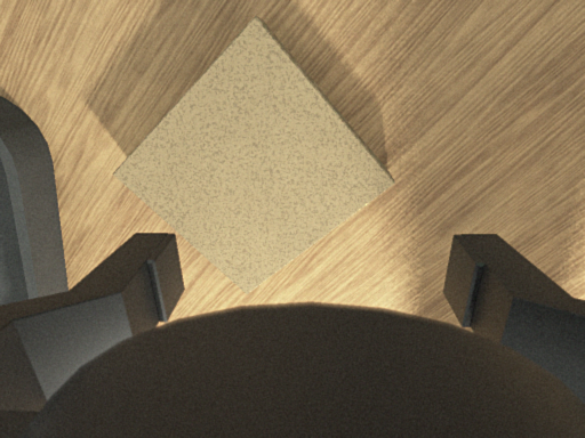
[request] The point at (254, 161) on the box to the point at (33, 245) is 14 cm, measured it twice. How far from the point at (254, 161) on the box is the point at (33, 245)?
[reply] 14 cm
